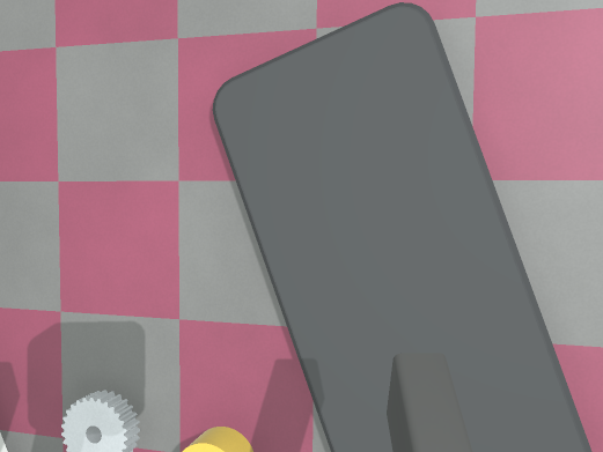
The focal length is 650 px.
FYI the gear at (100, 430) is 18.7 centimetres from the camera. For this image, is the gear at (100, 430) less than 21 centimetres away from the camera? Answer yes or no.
Yes.
